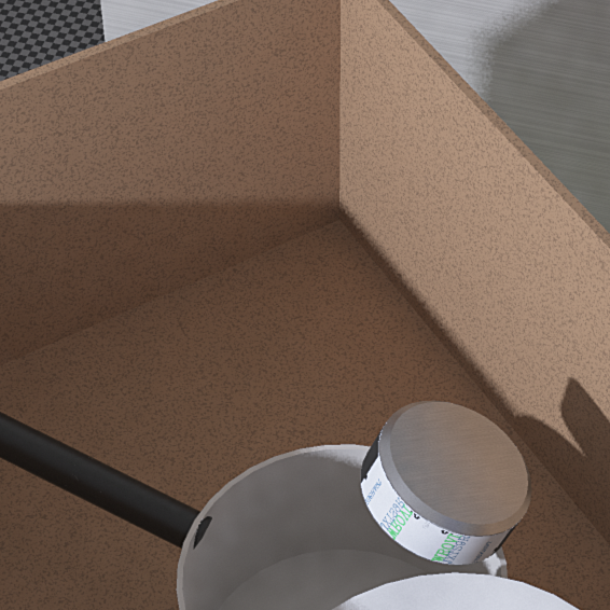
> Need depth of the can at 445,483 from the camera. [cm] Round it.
103 cm
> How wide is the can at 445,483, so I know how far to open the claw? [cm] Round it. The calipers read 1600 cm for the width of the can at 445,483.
1600 cm can't be right. It looks like about 8 cm.
